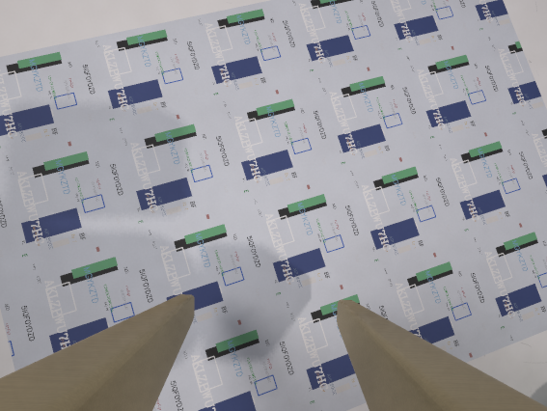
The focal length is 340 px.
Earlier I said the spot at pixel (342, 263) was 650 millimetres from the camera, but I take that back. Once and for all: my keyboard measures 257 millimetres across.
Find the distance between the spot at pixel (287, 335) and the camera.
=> 160 millimetres.
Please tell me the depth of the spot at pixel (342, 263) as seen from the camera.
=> 168 millimetres.
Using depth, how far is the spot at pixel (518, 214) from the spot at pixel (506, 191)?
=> 14 millimetres.
